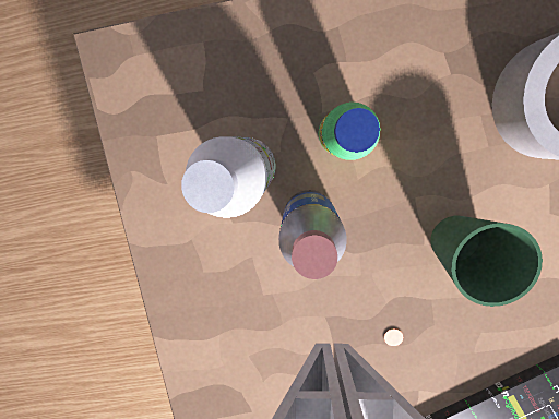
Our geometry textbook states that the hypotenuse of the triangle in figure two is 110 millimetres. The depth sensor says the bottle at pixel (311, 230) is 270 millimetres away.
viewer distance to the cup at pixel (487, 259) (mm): 376
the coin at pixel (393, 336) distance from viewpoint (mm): 424
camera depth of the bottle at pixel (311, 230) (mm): 270
